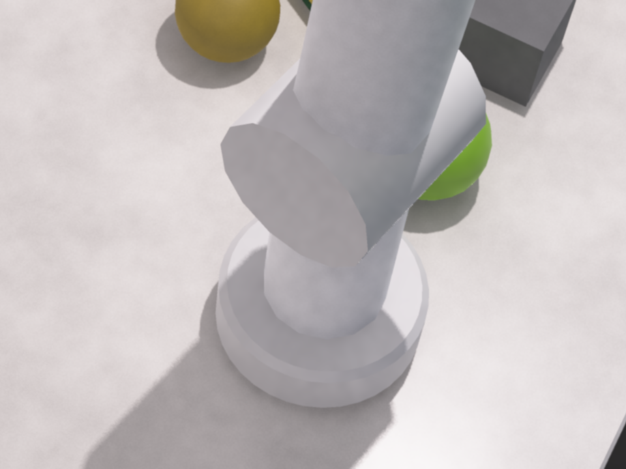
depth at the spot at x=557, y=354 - 97.2 cm
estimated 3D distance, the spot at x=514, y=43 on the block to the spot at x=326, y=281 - 20.8 cm
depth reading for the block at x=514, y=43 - 101.3 cm
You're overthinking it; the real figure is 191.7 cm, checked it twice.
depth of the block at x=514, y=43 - 191.7 cm
